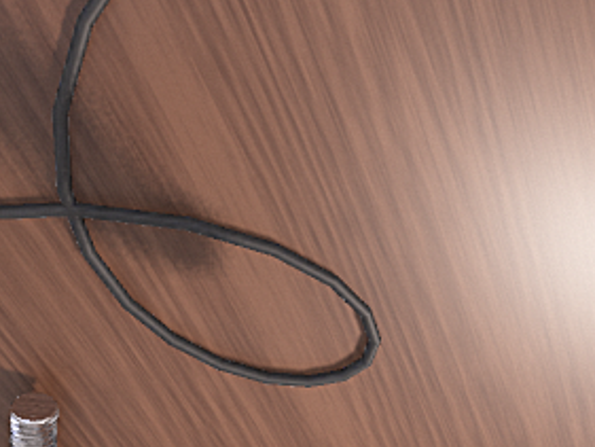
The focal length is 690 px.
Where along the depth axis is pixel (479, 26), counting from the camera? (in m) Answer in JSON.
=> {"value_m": 0.15}
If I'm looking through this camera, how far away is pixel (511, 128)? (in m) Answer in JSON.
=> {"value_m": 0.16}
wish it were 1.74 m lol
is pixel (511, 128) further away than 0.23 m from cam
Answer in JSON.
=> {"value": false}
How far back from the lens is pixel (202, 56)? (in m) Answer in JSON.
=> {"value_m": 0.14}
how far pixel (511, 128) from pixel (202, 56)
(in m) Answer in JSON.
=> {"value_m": 0.07}
